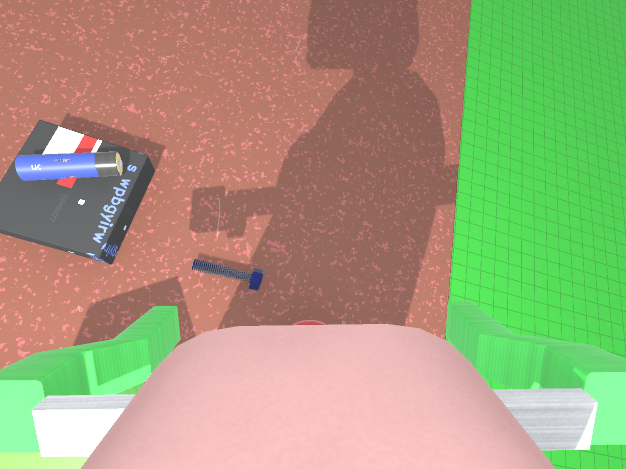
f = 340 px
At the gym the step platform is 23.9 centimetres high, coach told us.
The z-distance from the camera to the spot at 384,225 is 27.3 centimetres.
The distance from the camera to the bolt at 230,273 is 22.5 centimetres.
